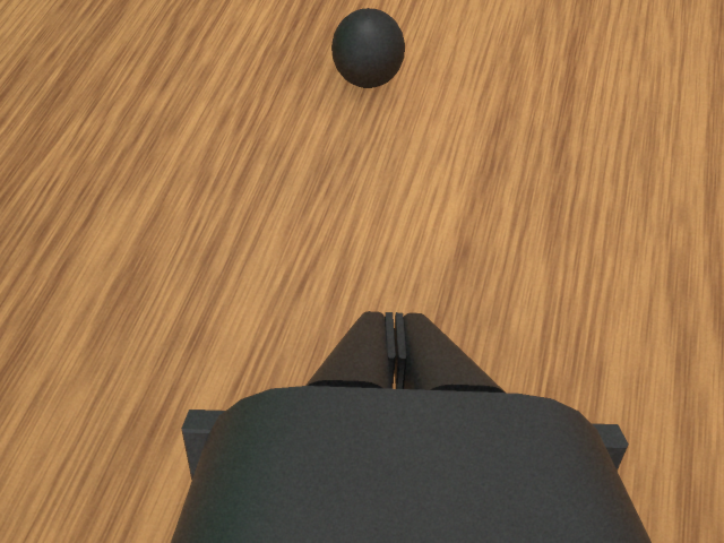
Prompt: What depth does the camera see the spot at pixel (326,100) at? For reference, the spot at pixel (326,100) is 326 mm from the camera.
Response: 326 mm

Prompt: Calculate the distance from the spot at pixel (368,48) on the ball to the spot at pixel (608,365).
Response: about 211 mm

